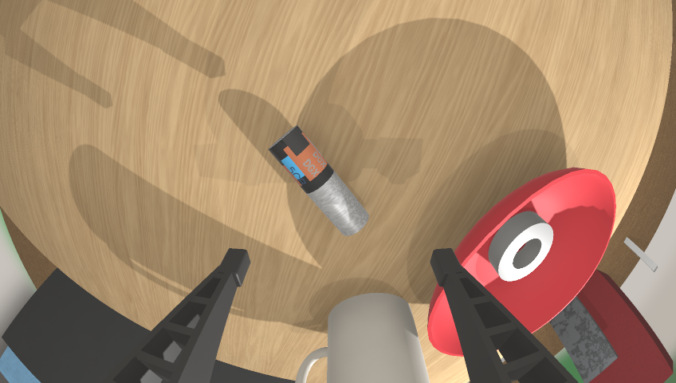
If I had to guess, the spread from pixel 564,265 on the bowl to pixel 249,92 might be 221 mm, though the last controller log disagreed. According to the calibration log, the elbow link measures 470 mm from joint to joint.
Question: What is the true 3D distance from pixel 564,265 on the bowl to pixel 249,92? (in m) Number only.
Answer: 0.321

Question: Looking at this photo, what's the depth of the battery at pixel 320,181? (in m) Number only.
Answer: 0.133

